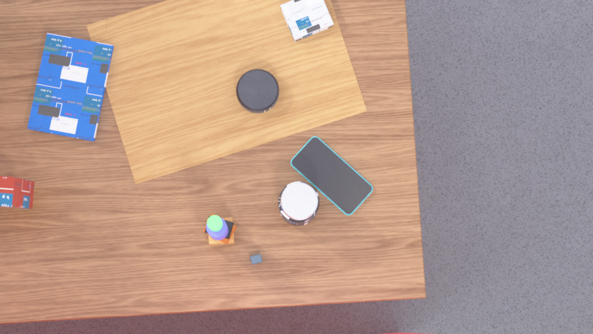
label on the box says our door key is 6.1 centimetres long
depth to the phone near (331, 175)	288 centimetres
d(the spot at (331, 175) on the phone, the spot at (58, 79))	58 centimetres
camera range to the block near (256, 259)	285 centimetres
